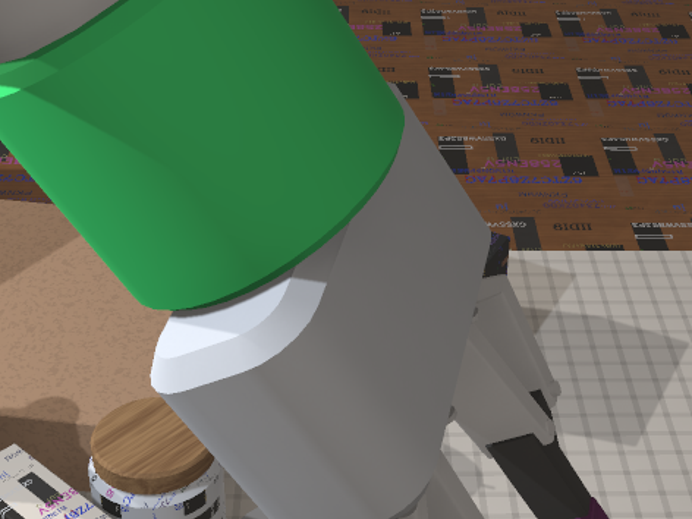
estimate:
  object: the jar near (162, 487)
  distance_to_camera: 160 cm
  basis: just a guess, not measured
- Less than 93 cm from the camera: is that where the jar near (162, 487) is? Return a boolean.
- true
